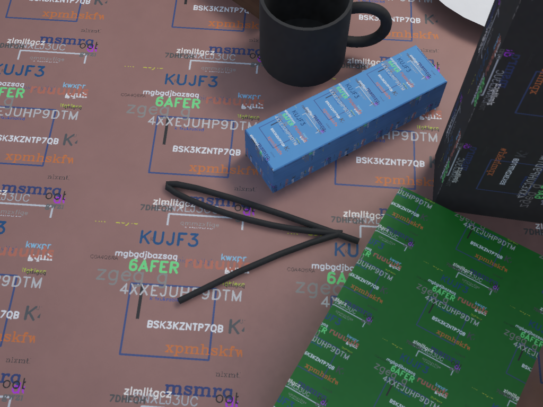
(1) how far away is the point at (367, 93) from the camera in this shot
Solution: about 0.649 m
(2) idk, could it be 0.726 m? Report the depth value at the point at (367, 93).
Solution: about 0.649 m
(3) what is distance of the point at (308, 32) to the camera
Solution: about 0.631 m
